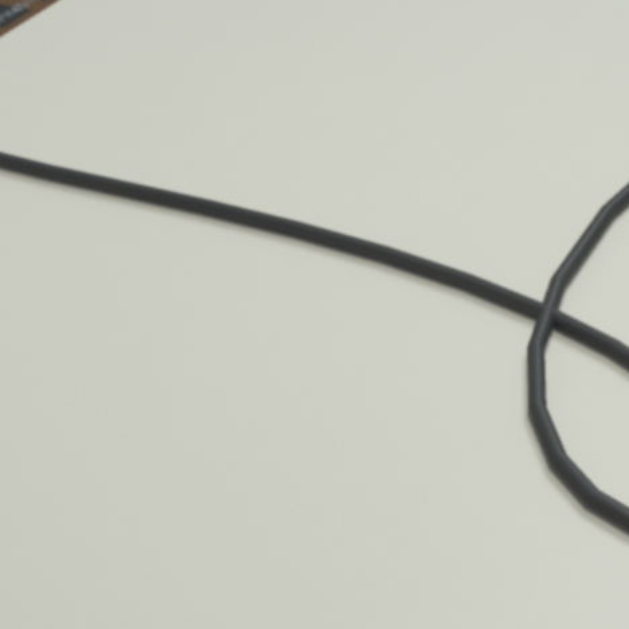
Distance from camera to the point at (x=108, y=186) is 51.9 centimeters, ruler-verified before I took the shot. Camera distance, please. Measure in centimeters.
51.9 centimeters
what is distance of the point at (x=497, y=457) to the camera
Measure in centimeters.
about 41.6 centimeters
